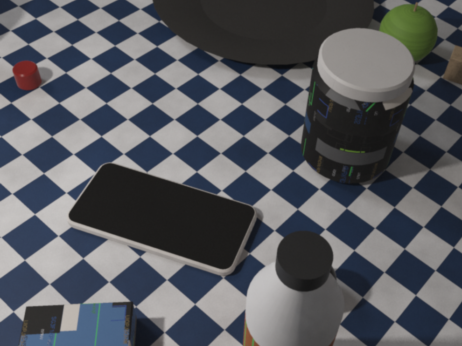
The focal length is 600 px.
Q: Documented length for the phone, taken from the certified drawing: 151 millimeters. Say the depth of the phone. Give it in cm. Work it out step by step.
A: True size: about 15.1 cm (given)
Endpoints: (82, 191), (245, 243)
Size in the image = sqrt((245 - 82)^2 + (243 - 191)^2) = 171 px
Distance from the camera = focal length * true size / size in the image = 600 * 15.1 / 171 = 53.0 cm
